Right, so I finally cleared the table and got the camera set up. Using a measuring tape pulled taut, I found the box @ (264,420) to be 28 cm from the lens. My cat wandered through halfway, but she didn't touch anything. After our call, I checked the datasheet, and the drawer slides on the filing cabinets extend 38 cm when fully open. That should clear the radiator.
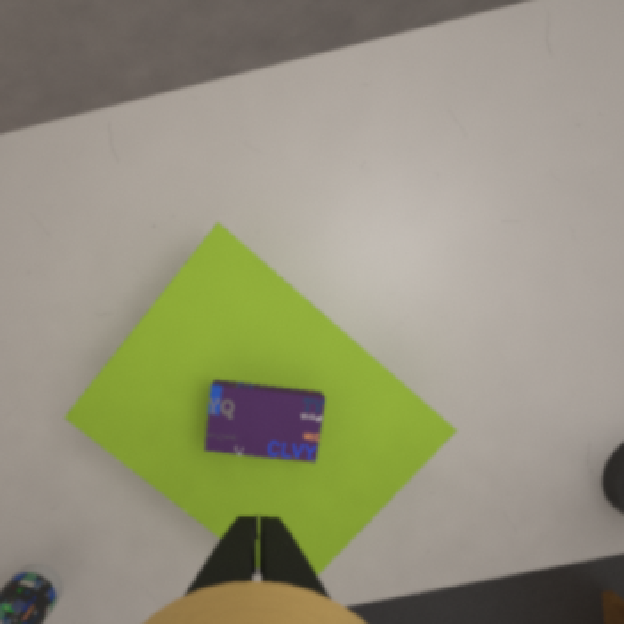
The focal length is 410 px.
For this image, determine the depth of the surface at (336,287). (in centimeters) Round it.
~39 cm.

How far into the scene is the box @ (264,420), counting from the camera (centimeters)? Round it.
28 cm.

